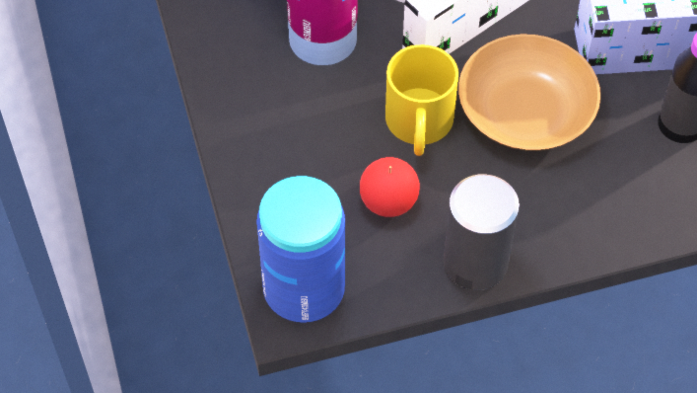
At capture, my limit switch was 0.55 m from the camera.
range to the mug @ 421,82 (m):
1.67
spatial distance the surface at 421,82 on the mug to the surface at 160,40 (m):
1.15
